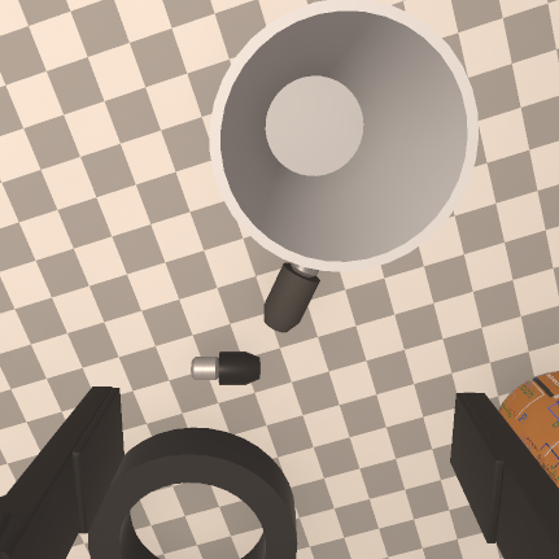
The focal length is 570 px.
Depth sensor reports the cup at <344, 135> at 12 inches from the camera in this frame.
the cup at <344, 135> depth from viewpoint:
12 inches.
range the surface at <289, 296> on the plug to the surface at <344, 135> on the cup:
4 inches.
